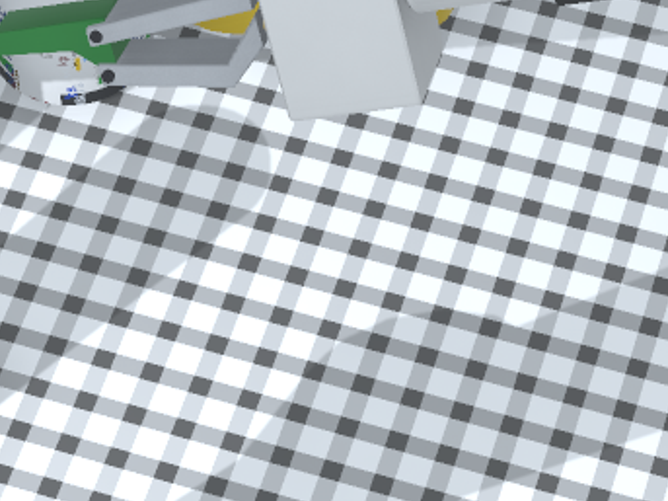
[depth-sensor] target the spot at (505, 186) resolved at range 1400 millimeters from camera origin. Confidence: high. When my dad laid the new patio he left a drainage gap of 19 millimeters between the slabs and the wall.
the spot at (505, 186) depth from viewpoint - 1400 millimeters
